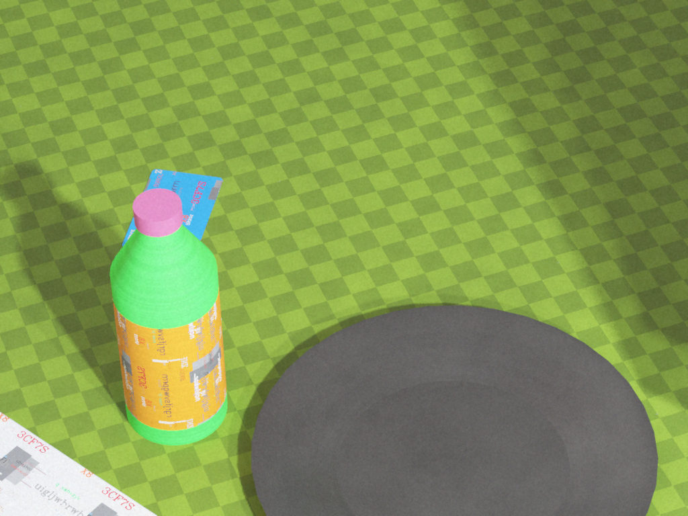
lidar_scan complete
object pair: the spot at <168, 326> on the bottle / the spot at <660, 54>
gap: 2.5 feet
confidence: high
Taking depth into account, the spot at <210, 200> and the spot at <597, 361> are 1.5 feet apart.
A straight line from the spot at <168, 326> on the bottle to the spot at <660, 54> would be 2.5 feet long.
